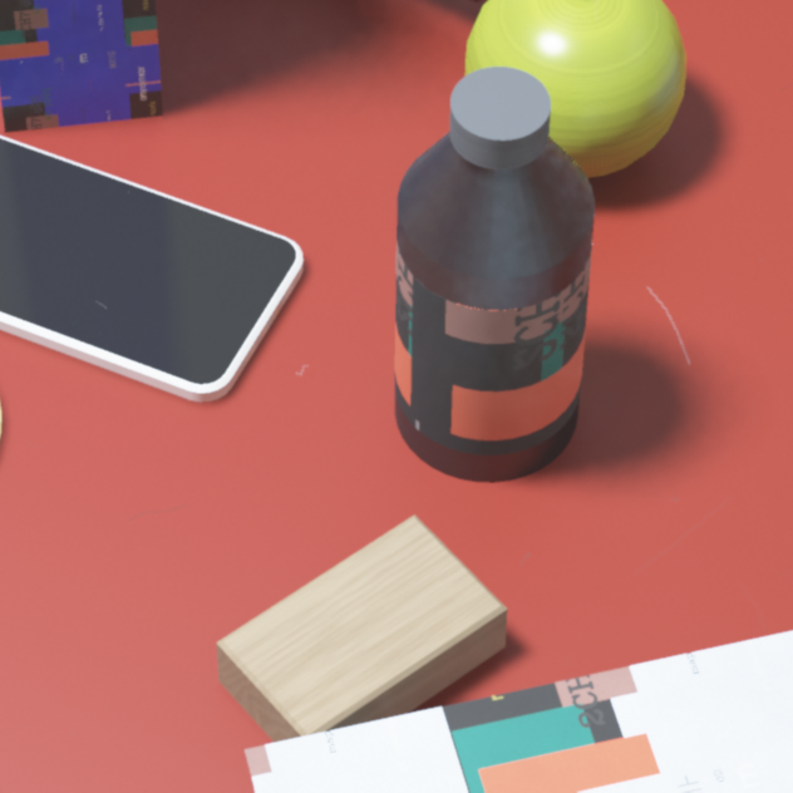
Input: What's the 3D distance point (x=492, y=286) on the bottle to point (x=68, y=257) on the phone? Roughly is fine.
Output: 0.19m
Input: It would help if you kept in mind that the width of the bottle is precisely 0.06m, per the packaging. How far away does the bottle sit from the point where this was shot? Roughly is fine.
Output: 1.03m.
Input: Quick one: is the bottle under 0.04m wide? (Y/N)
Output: N
